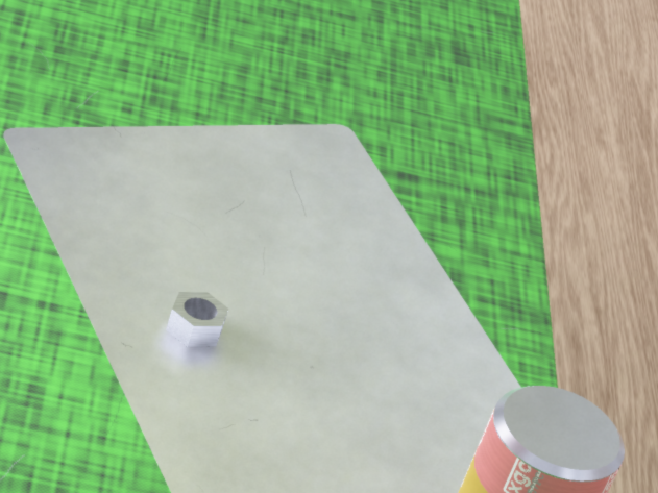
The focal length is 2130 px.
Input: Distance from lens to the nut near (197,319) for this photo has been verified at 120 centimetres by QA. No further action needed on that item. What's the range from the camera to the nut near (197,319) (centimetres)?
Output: 120 centimetres
